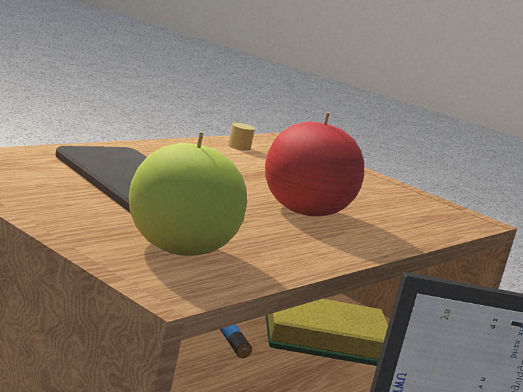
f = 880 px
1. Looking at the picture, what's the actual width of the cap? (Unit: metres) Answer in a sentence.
The width of the cap is 0.022 m.
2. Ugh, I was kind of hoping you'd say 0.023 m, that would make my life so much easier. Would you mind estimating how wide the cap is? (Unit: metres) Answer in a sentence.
Measured across, the cap comes to 0.022 m.
